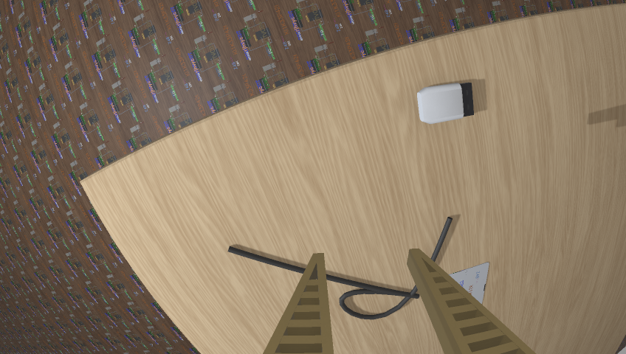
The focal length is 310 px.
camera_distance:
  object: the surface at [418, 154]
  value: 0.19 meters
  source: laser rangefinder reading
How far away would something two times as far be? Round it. 0.38 meters
